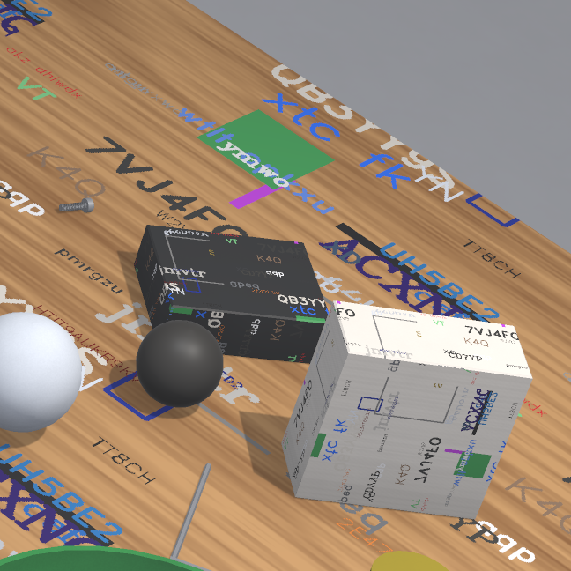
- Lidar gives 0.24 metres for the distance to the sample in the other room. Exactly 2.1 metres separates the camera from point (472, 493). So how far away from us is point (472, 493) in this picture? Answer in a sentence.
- That's 2.1 metres.
